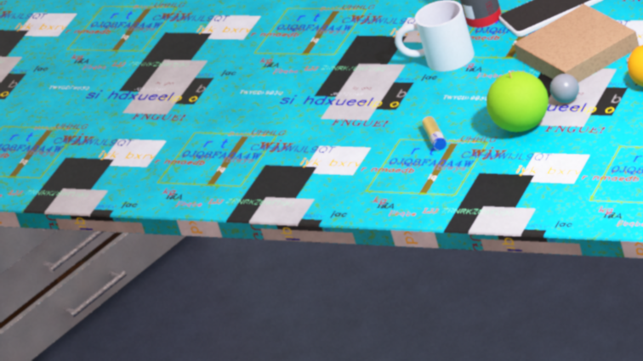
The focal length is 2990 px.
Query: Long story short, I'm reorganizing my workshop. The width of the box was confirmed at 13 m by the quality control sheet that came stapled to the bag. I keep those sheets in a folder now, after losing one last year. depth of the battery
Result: 406 cm, roughly.
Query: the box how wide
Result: I think there's been a mix-up: it looks like 13 cm, not 13 m.
